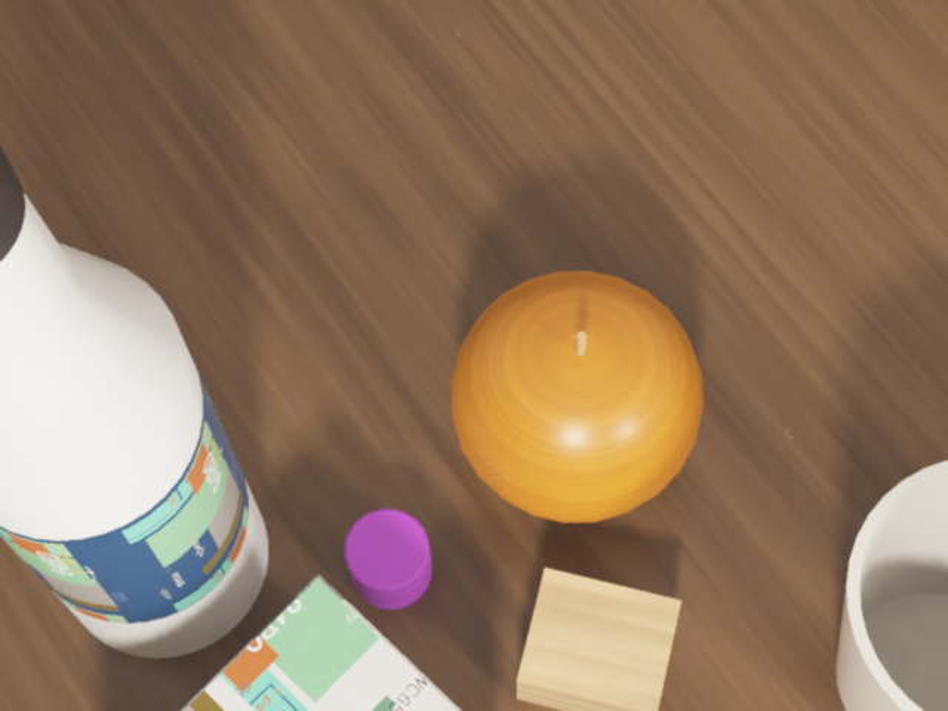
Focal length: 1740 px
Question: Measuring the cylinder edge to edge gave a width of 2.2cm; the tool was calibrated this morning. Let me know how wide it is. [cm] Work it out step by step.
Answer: Real span ≈ 2.2 cm (as stated)
Answer: 2.2 cm
